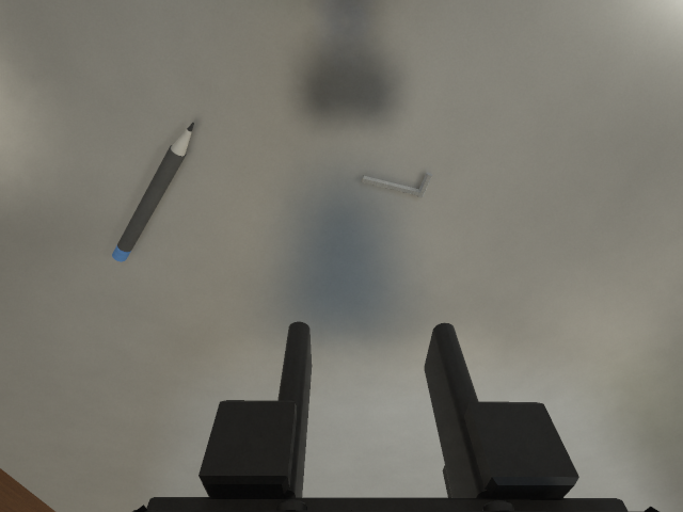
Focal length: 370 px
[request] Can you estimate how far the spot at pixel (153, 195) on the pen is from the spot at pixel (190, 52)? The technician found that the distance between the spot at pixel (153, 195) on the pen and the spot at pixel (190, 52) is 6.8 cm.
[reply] It's 6.8 cm, as stated.
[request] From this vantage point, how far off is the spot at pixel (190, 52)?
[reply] That's 14.7 cm.
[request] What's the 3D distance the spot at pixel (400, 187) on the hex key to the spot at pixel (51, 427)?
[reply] 37.3 cm
